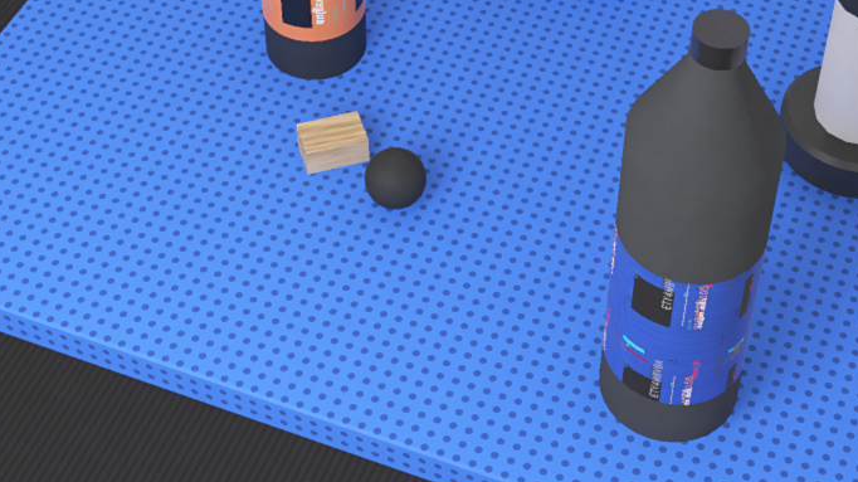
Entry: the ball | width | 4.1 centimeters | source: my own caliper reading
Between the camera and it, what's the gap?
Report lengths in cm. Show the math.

True span = 4.1 cm (from the question)
Edges: (365, 178), (425, 178)
Span in the image = 425 − 365 = 60 px
Focal length ≈ 1830 px
Depth = focal length × true span / span in the image = 1830 × 4.1 / 60 = 125.0 cm
